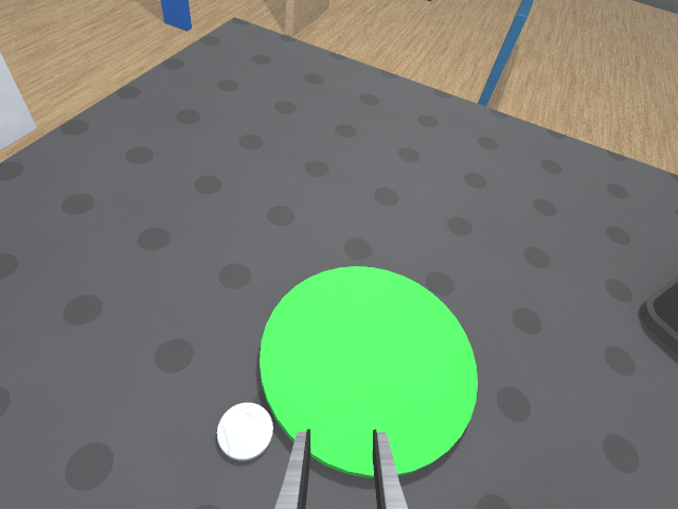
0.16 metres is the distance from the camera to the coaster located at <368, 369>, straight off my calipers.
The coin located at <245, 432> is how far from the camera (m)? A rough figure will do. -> 0.14
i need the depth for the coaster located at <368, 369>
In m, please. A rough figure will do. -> 0.16
